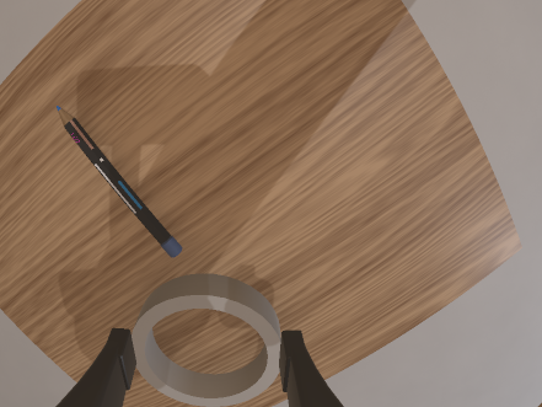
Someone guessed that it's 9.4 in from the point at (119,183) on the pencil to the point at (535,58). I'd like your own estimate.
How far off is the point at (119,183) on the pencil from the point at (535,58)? 10.3 in
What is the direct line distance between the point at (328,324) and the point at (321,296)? 0.9 in
